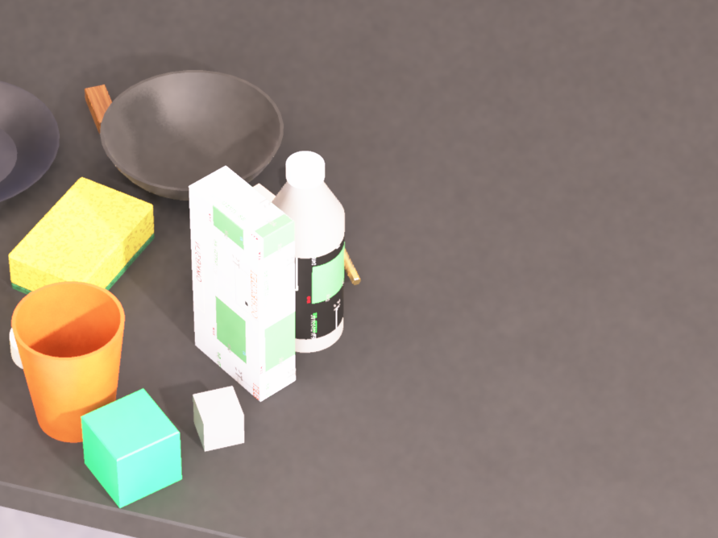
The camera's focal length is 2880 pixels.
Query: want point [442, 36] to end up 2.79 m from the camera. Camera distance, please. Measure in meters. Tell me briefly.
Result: Point [442, 36] sits about 2.66 m away.
